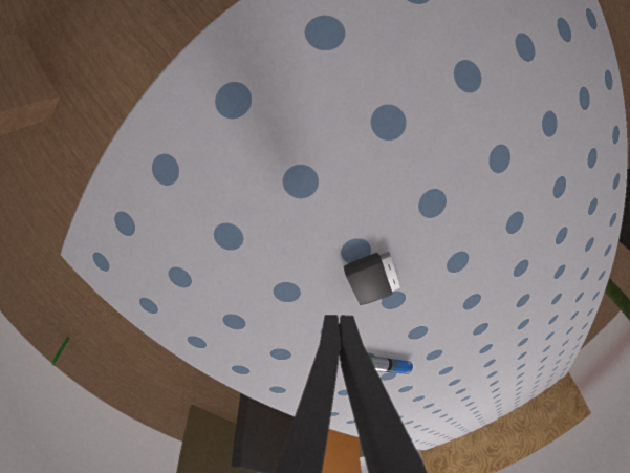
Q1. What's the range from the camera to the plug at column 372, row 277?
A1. 6 inches

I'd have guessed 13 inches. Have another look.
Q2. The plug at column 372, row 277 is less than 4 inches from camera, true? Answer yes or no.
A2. no

